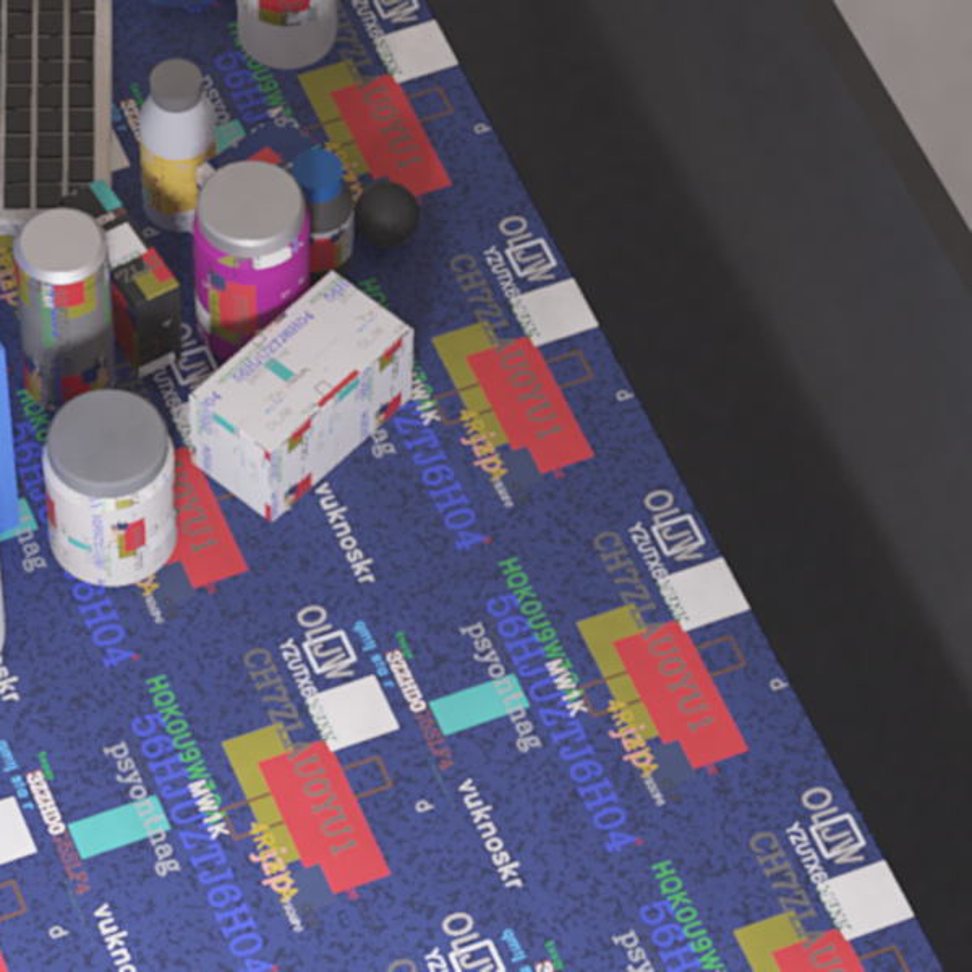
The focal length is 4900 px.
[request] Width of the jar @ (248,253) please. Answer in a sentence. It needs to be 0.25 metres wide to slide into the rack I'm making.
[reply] The width of the jar @ (248,253) is 0.06 metres.
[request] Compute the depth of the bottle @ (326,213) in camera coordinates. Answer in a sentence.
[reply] In camera coordinates, the bottle @ (326,213) has a depth of 2.84 metres.
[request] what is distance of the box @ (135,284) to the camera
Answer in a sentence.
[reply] The box @ (135,284) sits 2.81 metres from the camera.
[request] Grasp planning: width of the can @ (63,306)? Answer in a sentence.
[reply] The span of the can @ (63,306) from edge to edge is 0.05 metres.
